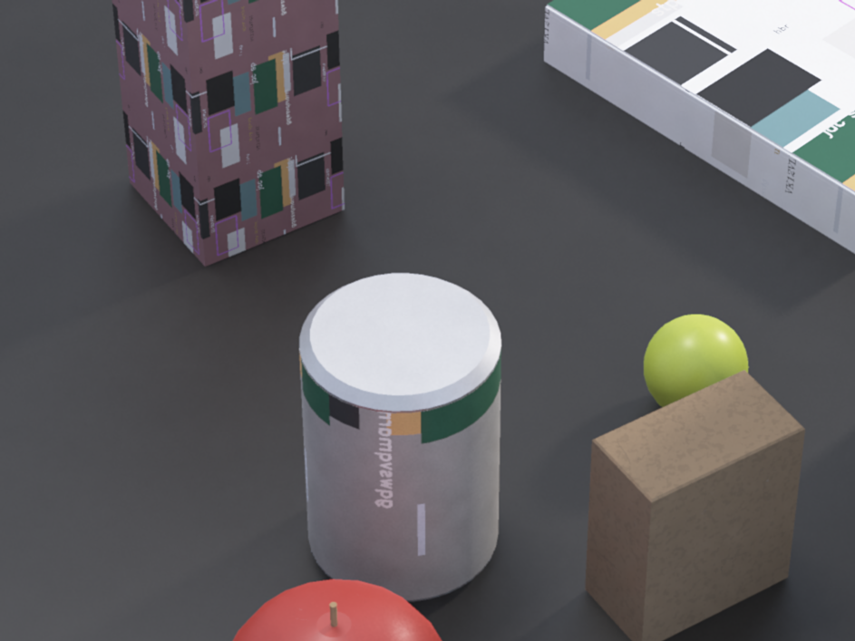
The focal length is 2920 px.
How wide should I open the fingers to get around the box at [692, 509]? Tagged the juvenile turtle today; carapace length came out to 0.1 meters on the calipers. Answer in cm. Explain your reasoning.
Distance from the camera ≈ 110.1 cm
Endpoints: (587, 560), (802, 452)
Apparent size = √((802 − 587)² + (560 − 452)²) = 241 px
Real size = distance from the camera × apparent size / focal length = 110.1 × 241 / 2920 = 9.1 cm
